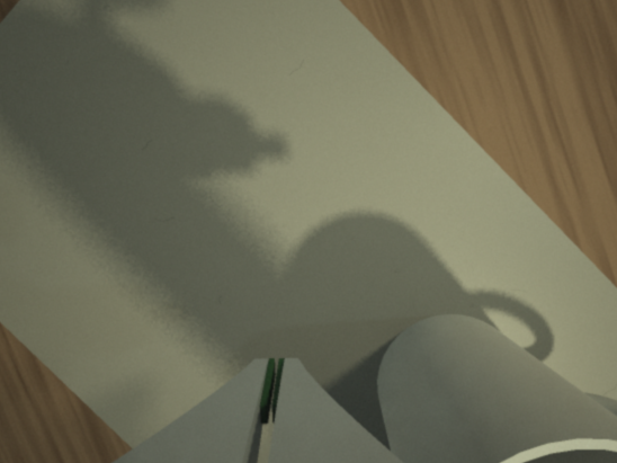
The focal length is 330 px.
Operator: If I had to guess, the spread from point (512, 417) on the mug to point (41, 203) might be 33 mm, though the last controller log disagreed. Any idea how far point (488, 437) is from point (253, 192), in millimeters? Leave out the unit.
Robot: 162
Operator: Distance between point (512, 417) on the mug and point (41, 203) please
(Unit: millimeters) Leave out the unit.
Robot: 267
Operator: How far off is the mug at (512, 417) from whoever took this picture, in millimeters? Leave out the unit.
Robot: 101
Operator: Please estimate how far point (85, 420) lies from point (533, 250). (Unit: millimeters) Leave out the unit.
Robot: 301
